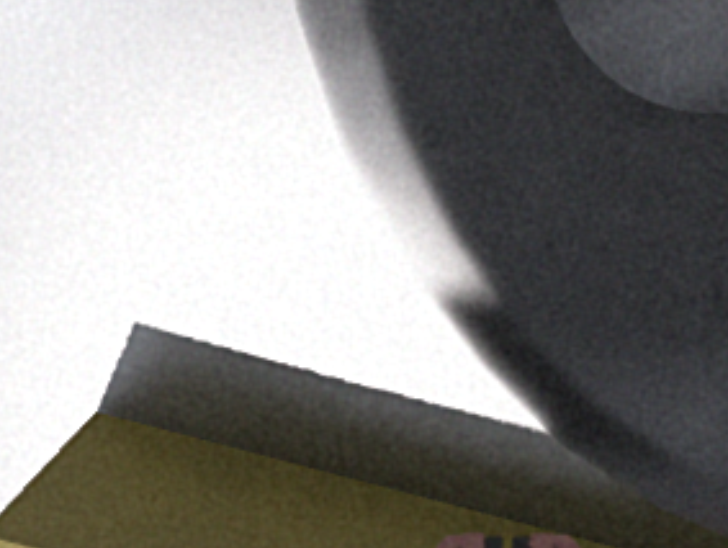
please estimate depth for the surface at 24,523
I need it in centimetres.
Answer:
13.2 centimeters.
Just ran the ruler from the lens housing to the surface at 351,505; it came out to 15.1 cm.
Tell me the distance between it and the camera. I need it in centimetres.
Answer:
15.1 centimeters.
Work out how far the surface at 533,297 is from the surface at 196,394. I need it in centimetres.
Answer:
11.1 centimeters.
